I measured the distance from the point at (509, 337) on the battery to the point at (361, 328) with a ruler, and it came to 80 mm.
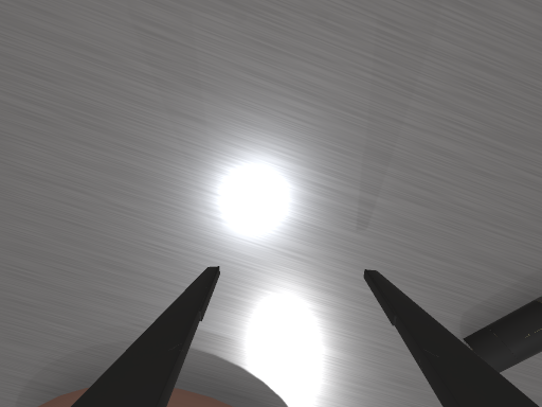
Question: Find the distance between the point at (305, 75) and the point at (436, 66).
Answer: It comes to 63 mm.

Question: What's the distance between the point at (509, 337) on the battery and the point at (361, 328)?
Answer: You said it's 80 mm.

